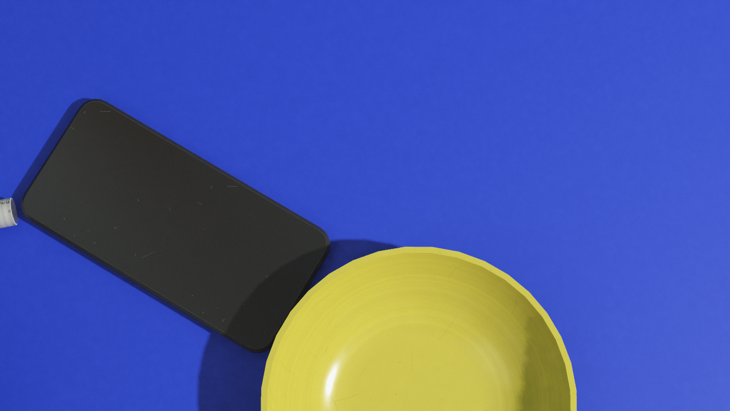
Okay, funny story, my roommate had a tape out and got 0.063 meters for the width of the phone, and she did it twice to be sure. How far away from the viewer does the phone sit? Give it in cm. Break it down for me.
Actual size ≈ 6.3 cm, as given
Edge pixels: (139, 285), (212, 164)
Size in the image = sqrt((212 - 139)^2 + (285 - 164)^2) = 141 px
Focal length ≈ 1510 px
Distance = focal length * actual size / size in the image = 1510 * 6.3 / 141 = 67.5 cm
